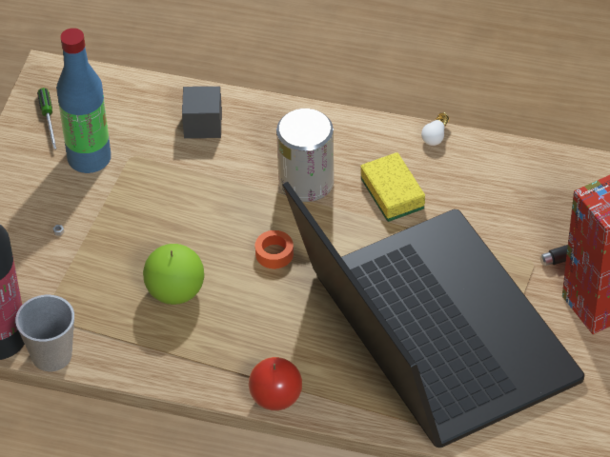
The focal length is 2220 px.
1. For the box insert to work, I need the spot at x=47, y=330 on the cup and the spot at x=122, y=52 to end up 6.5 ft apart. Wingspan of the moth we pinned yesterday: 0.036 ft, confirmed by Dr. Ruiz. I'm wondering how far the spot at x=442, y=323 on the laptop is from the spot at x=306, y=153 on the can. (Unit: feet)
0.9
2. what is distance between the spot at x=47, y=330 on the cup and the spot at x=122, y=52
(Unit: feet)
5.2
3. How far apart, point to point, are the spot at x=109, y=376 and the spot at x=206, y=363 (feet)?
0.4
